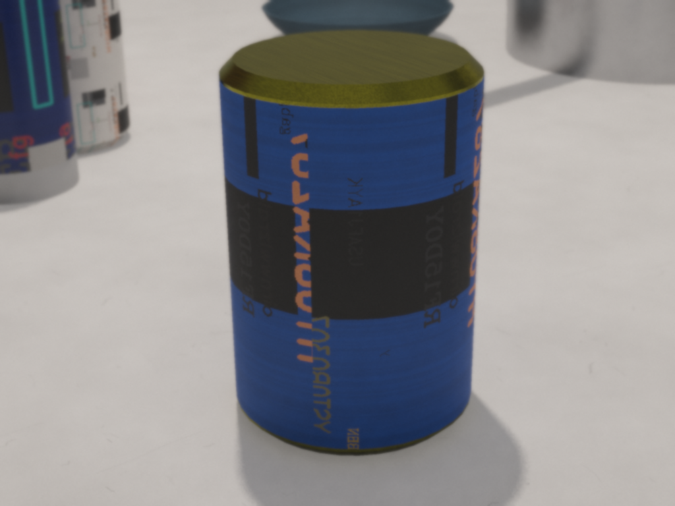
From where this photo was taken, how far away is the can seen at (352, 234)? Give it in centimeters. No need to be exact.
28
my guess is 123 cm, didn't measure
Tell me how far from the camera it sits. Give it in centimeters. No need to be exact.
28
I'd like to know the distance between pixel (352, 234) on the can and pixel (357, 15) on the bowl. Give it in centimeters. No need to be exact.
60
